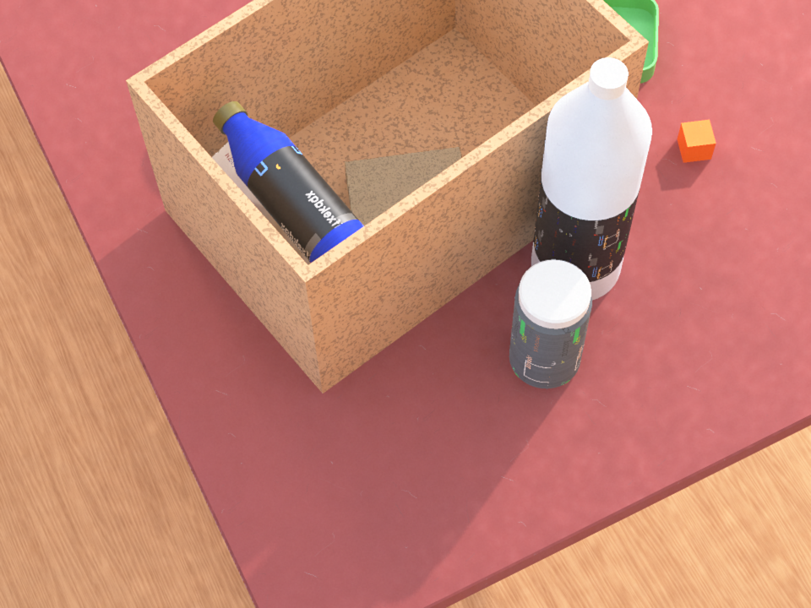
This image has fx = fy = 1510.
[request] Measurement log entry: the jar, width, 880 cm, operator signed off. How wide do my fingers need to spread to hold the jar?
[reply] I think there's been a mix-up: it looks like 7 cm, not 880 cm.
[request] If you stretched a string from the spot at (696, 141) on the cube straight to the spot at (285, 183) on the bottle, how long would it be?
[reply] 44 cm
